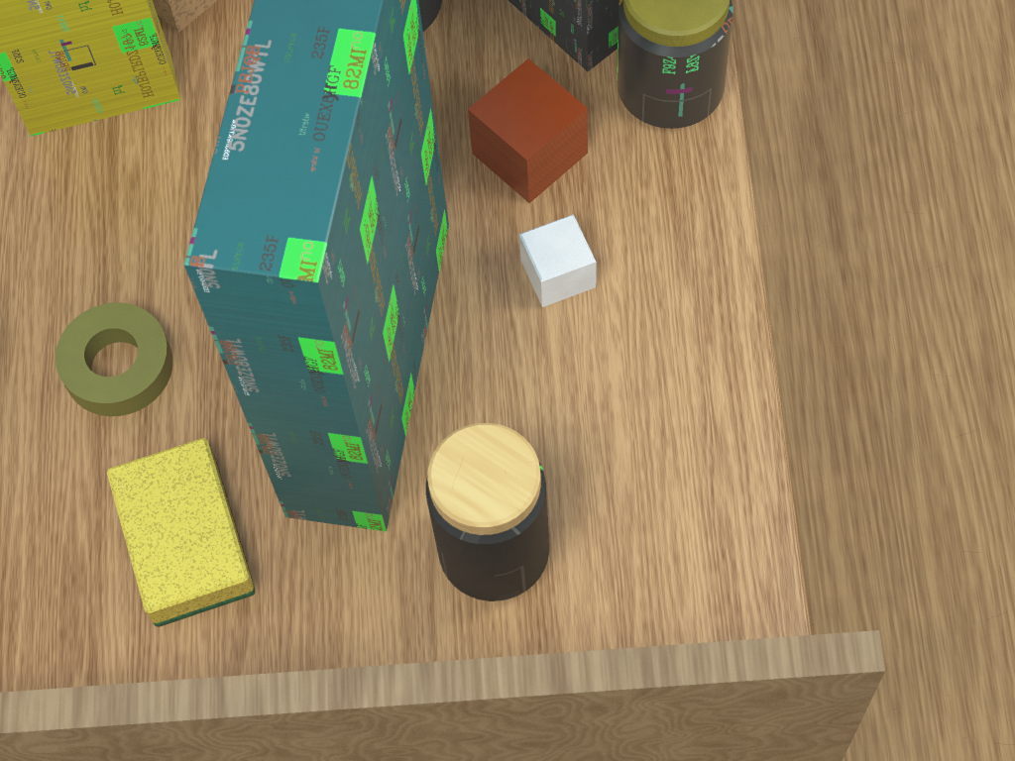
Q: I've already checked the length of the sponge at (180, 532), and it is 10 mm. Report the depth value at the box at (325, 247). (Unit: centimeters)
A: I'd estimate 84cm.
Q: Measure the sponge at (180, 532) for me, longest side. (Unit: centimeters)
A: I think there's been a mix-up: it looks like 10cm, not 10 mm.
